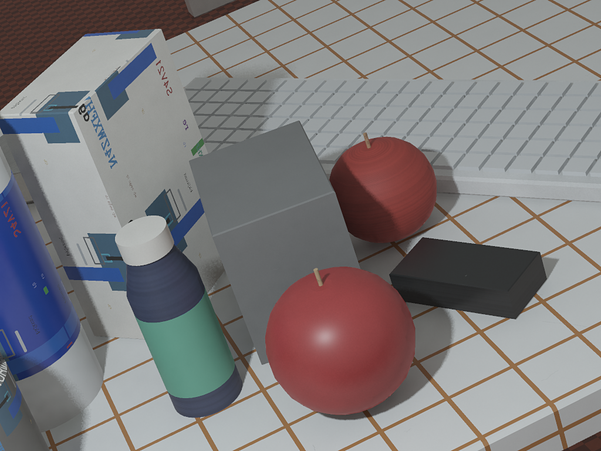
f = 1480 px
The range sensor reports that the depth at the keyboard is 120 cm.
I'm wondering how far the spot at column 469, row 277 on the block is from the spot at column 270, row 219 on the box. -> It comes to 13.9 cm.
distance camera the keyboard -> That's 120 cm.
